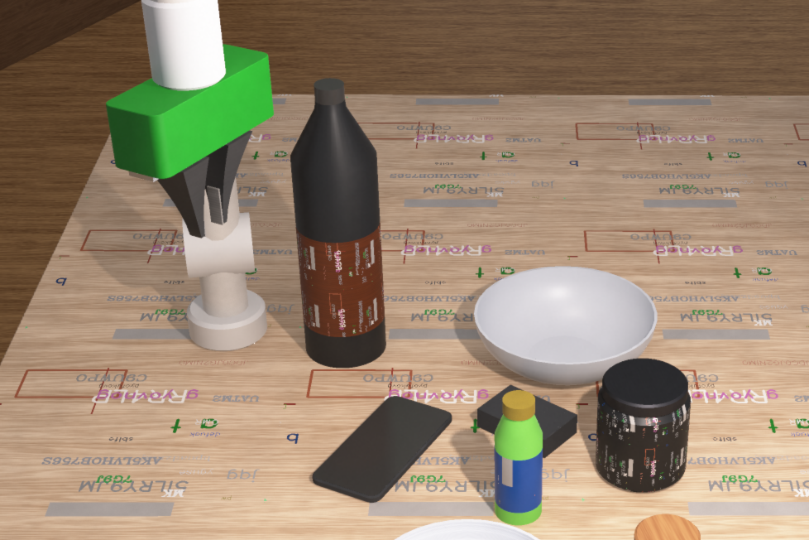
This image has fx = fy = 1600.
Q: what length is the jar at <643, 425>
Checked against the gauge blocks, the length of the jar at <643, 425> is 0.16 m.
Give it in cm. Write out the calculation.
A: Real span ~ 16.0 cm (your figure)
Answer: 16.0 cm
